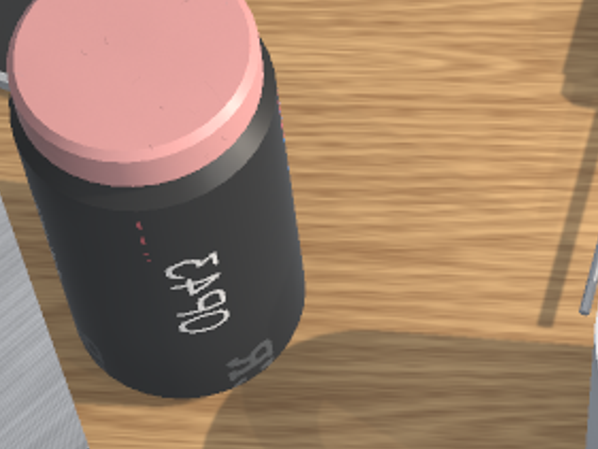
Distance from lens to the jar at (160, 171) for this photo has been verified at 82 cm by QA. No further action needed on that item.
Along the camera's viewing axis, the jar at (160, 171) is 82 cm out.
